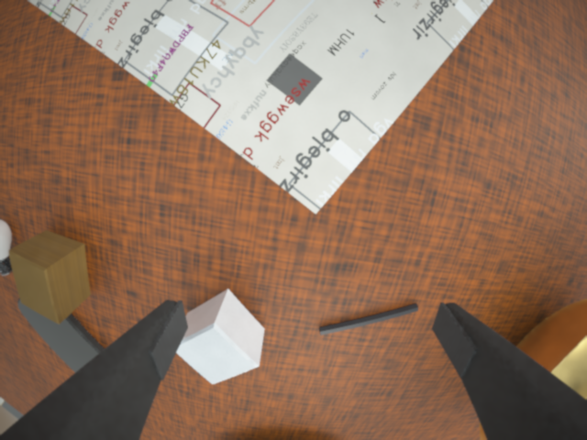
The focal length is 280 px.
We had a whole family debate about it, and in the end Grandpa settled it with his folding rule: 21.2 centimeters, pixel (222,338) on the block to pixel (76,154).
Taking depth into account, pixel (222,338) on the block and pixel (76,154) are 21.2 centimeters apart.
